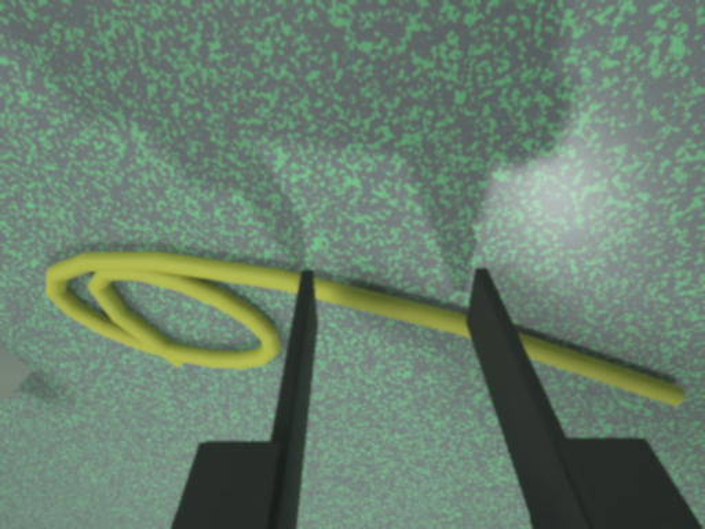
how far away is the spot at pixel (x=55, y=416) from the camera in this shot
around 229 millimeters
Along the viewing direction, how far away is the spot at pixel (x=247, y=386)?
around 183 millimeters
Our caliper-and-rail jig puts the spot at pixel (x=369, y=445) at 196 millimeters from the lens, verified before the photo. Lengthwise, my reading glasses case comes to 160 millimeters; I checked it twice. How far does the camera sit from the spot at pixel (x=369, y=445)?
196 millimeters
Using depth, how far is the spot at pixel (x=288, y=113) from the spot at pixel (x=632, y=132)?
around 81 millimeters
